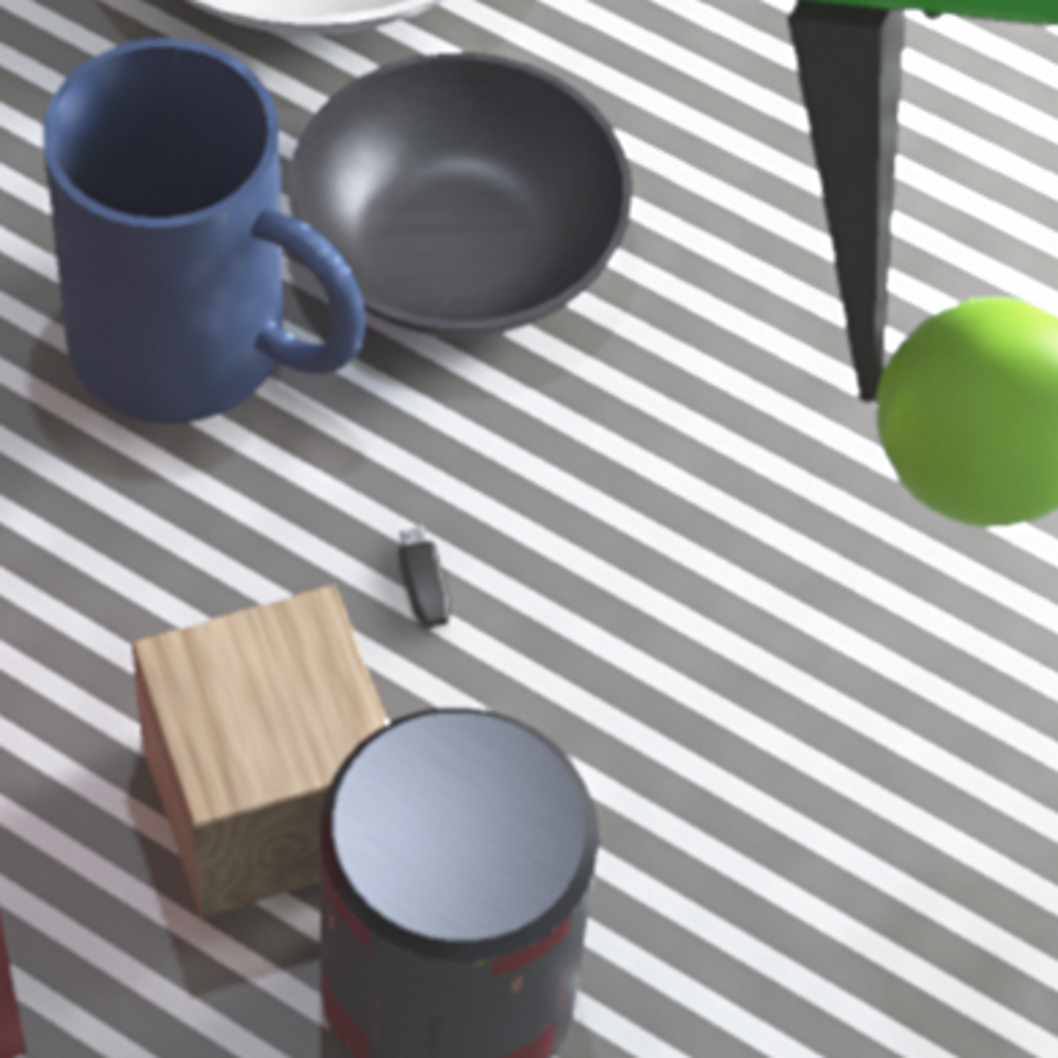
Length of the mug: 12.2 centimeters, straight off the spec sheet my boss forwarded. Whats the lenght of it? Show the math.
Physical size ≈ 12.2 cm (given)
No estimate is needed, so the answer is 12.2 cm.
